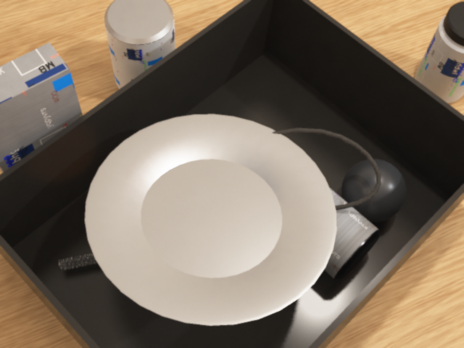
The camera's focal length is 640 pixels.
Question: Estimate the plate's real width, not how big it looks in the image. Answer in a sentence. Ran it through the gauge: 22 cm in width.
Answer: In reality, the plate is 22 cm wide.

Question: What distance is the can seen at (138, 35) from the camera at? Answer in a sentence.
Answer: The can seen at (138, 35) sits 65 cm from the camera.

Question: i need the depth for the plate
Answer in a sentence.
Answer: The distance from the camera to the plate is 57.3 cm.

